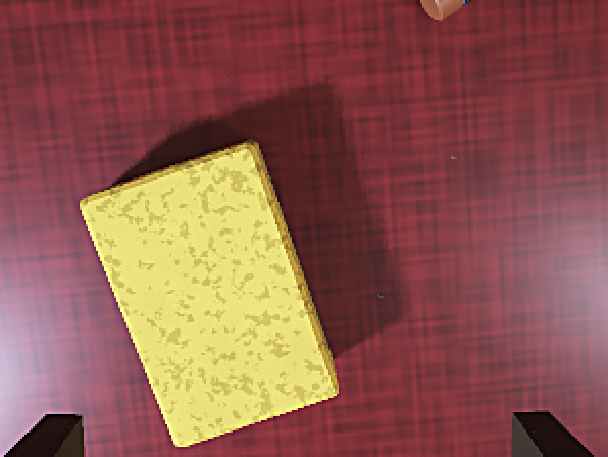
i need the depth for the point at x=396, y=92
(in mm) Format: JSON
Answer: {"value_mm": 232}
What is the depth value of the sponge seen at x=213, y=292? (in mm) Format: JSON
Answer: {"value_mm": 215}
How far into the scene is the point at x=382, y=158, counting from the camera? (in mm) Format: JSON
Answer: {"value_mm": 238}
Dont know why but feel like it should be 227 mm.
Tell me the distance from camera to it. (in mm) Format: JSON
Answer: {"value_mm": 238}
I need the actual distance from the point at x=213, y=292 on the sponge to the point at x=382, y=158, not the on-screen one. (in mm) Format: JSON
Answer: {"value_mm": 91}
